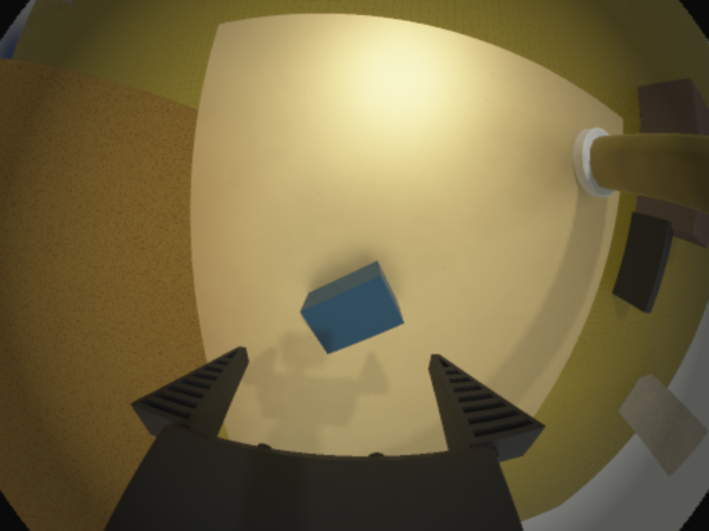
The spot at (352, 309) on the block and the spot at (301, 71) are 24.1 cm apart.
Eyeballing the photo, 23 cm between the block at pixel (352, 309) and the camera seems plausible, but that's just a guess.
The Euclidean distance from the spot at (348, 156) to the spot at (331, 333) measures 17 cm.
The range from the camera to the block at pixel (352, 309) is 23.2 cm.
